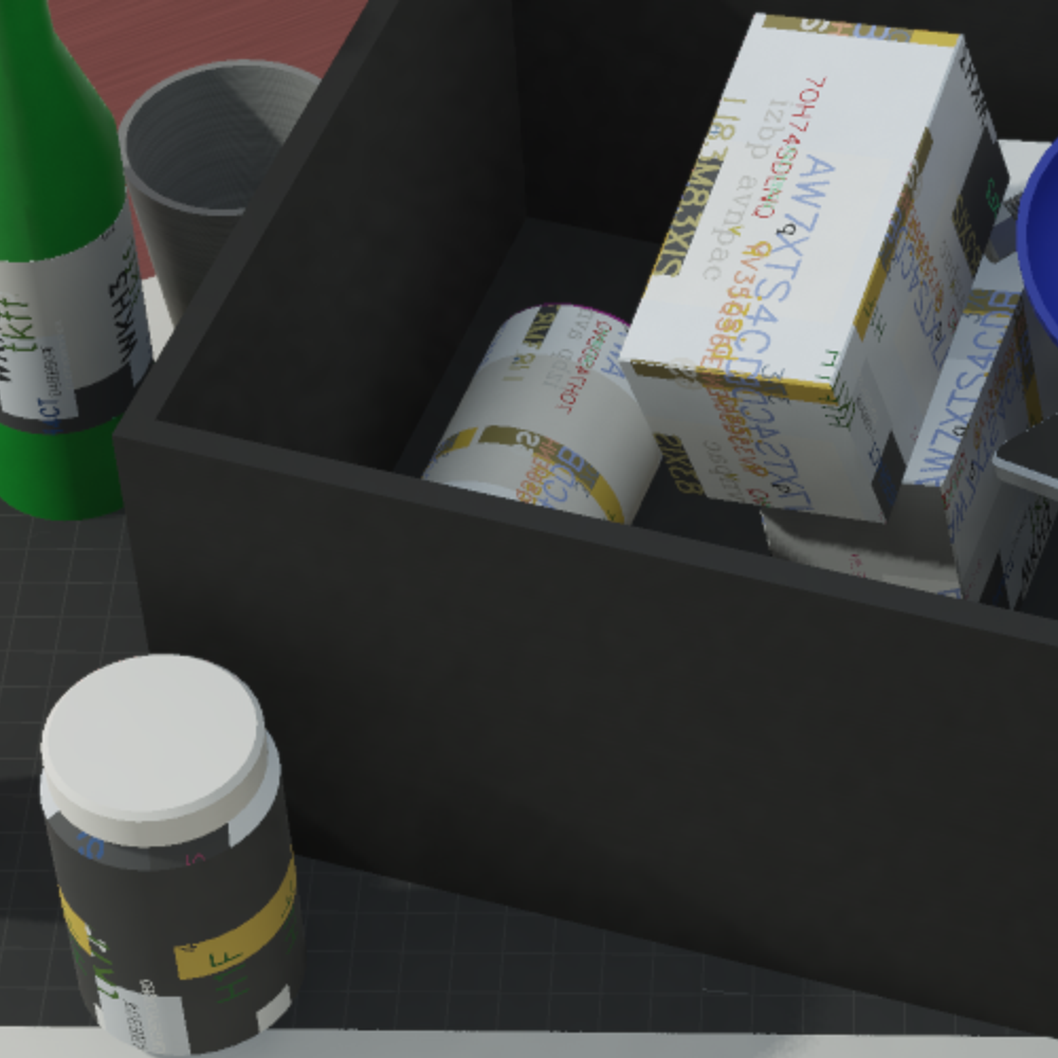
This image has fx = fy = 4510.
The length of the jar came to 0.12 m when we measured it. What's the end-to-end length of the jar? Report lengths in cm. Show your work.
True size = 12.0 cm (from the question)
No estimate is needed, so the answer is 12.0 cm.
